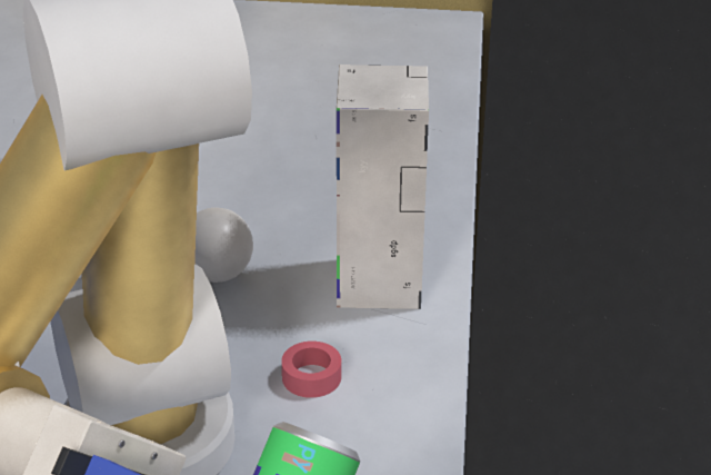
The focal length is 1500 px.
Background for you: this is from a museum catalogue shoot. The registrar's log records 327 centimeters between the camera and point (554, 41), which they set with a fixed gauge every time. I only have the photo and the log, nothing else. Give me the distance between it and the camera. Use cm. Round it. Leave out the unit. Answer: 327
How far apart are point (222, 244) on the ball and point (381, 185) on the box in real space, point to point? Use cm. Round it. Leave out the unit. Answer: 16
